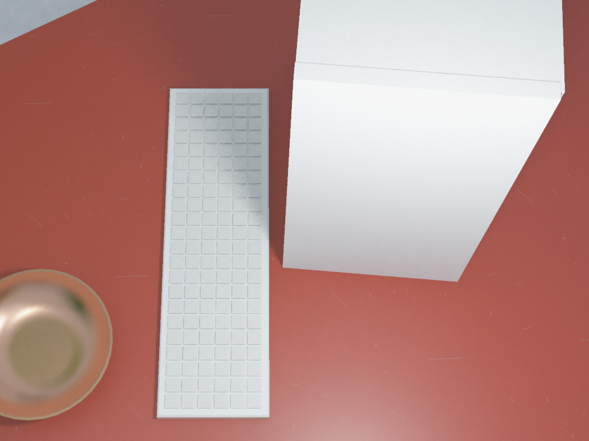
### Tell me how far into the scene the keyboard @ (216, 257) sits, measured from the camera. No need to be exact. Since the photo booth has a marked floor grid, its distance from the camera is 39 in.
39 in

